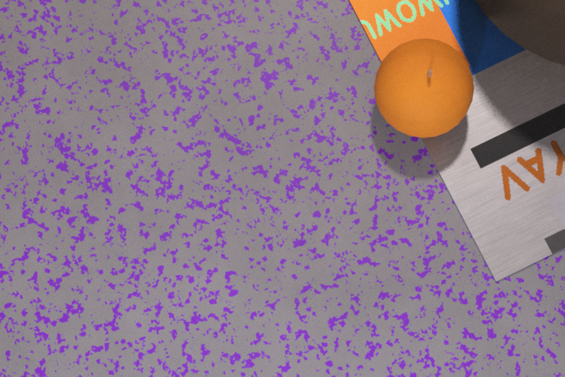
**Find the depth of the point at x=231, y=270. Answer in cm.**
Roughly 81.4cm

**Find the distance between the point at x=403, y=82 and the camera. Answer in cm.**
Roughly 77.9cm

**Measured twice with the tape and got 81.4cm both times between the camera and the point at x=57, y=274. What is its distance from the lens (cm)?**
81.4cm

